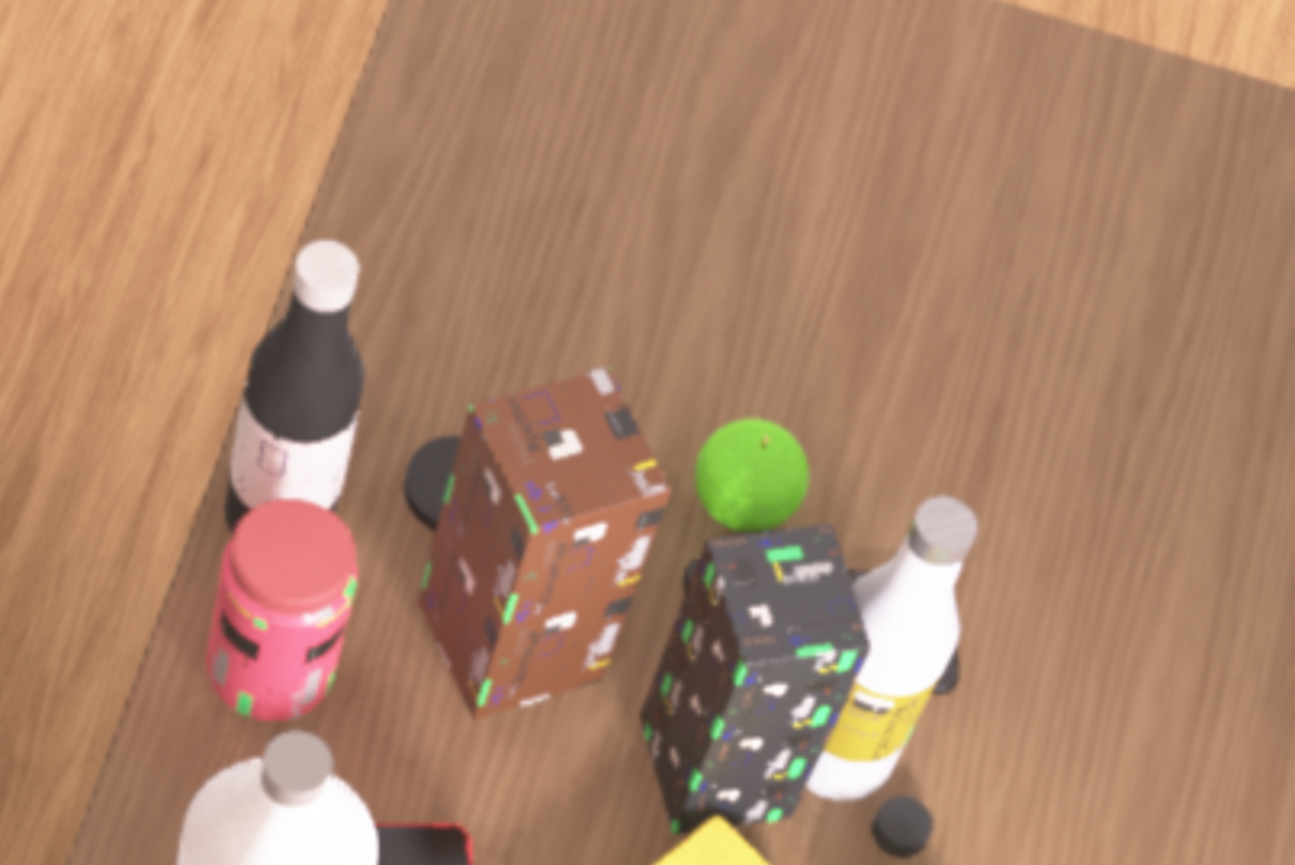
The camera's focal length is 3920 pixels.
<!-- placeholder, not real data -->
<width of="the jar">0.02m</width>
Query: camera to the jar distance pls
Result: 1.97m
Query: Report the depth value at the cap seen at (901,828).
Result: 2.06m
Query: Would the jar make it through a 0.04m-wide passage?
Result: nope
